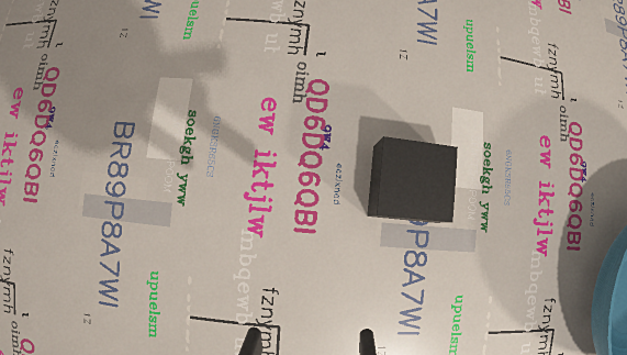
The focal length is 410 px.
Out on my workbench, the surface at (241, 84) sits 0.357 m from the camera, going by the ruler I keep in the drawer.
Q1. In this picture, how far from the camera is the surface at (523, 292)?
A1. It's 0.346 m away.

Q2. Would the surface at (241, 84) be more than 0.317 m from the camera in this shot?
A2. yes

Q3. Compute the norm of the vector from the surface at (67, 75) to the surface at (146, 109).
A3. Straight line: 0.103 m.

